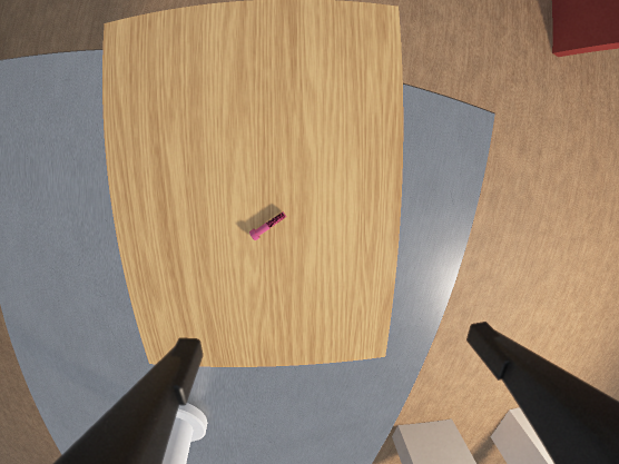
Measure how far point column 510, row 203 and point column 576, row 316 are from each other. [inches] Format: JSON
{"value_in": 39.5}
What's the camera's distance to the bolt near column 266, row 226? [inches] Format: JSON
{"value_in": 13.4}
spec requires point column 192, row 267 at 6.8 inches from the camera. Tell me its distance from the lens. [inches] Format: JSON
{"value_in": 14}
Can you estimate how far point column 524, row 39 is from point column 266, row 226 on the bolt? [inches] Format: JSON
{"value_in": 51}
